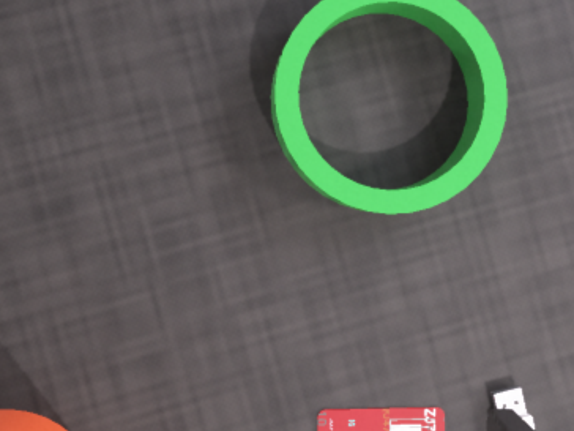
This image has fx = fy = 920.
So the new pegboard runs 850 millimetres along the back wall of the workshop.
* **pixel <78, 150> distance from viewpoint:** 381 millimetres
